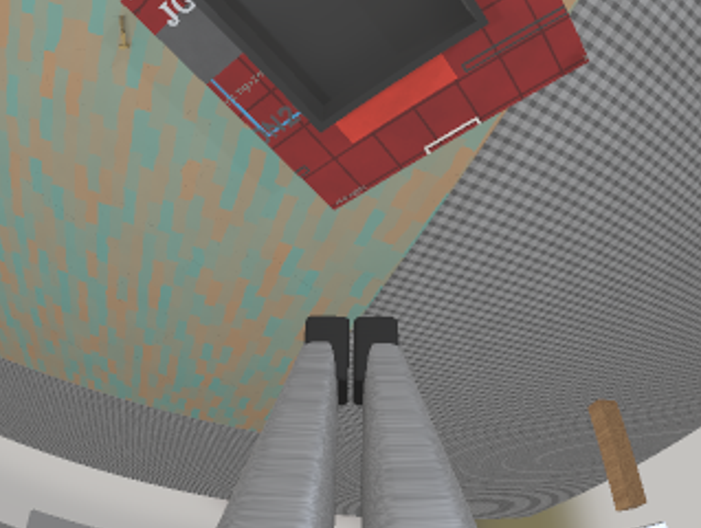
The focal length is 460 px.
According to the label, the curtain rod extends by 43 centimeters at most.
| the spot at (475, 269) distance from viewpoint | 166.4 centimeters |
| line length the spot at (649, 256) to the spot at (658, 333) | 70.9 centimeters |
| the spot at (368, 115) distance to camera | 40.7 centimeters |
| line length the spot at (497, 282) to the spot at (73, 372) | 146.3 centimeters |
